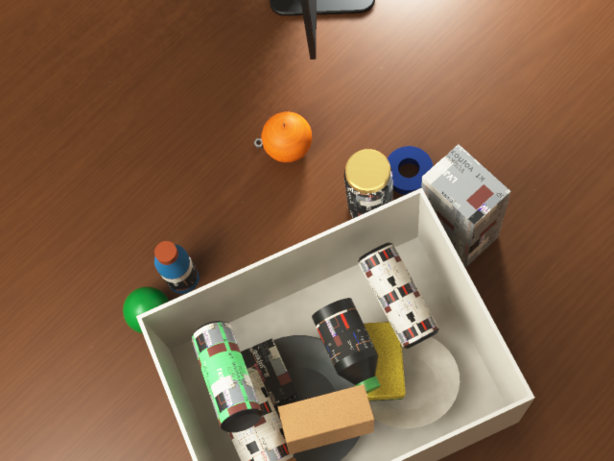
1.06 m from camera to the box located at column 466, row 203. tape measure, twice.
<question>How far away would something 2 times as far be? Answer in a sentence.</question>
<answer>Going by the figure you gave, it's 2.12 m.</answer>
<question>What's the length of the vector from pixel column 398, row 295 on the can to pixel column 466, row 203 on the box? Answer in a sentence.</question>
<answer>From pixel column 398, row 295 on the can to pixel column 466, row 203 on the box it is 0.12 m.</answer>
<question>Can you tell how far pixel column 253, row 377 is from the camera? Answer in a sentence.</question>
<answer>Pixel column 253, row 377 has a depth from the camera of 1.06 m.</answer>
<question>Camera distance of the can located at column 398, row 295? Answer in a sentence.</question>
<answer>Seen from the camera, the can located at column 398, row 295 lies at a depth of 1.06 m.</answer>
